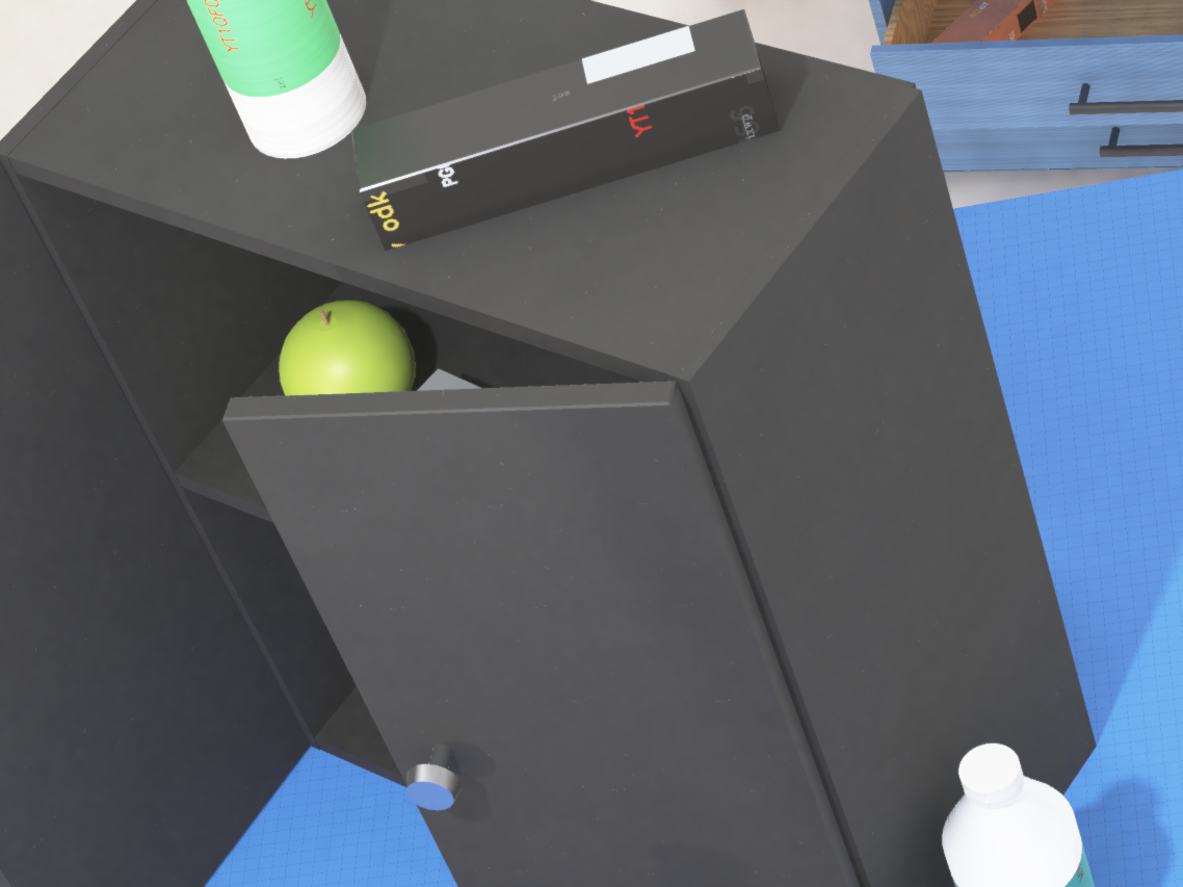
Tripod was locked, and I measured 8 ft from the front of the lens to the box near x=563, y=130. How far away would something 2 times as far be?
16 ft.

